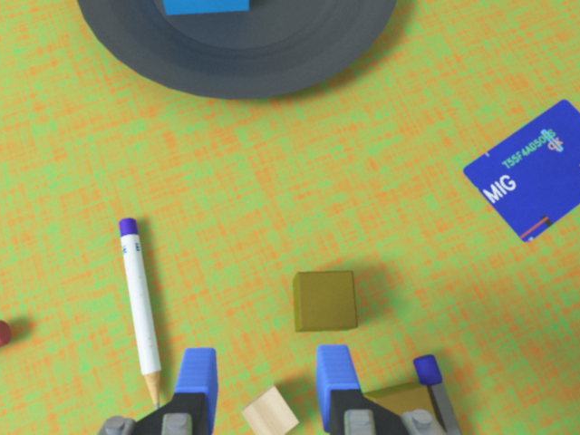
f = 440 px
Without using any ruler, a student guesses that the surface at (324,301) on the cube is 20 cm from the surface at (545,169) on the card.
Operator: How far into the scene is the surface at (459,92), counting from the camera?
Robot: 28.2 cm
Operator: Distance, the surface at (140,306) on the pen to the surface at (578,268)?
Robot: 23.5 cm
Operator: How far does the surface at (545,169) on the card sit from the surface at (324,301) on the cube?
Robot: 16 cm
